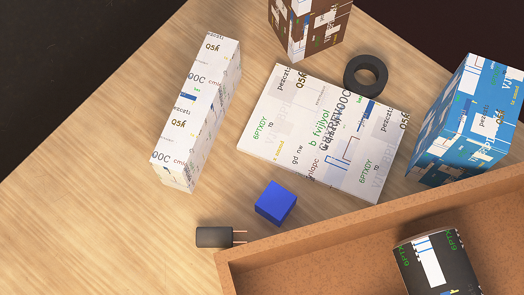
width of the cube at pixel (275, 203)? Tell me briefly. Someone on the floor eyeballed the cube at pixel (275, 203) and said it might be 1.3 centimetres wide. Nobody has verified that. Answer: Somewhere near 3.8 centimetres.
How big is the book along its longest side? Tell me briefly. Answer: Approximately 18.1 centimetres.
